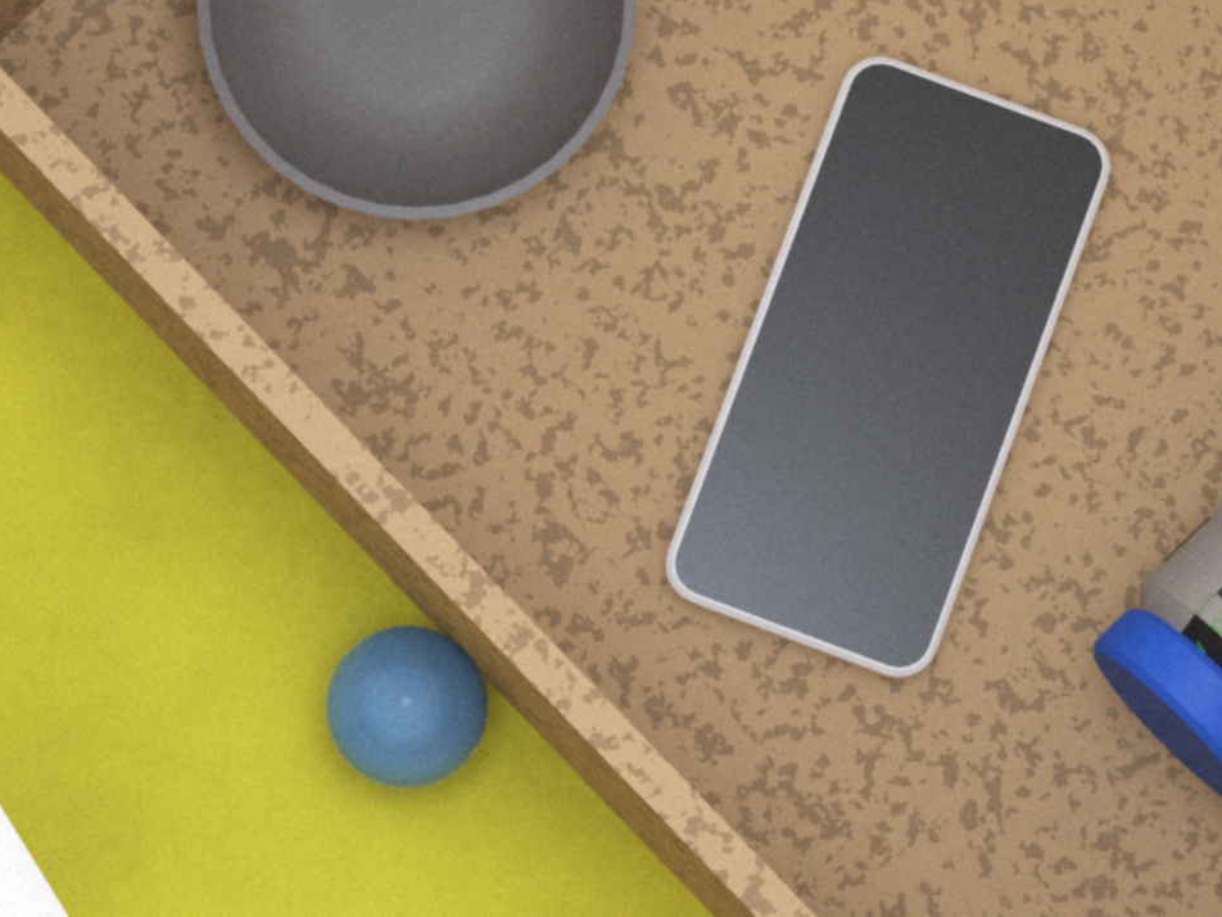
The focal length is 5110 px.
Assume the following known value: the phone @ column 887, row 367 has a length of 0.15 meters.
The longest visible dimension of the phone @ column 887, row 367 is 0.15 meters.
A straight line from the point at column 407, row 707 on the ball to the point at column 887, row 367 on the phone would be 0.15 meters long.
